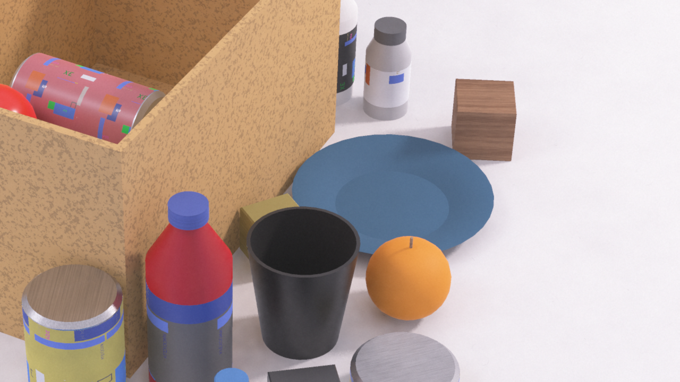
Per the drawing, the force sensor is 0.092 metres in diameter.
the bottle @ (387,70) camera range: 1.72 metres.
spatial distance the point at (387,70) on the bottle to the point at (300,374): 0.41 metres.
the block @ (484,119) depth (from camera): 1.68 metres.
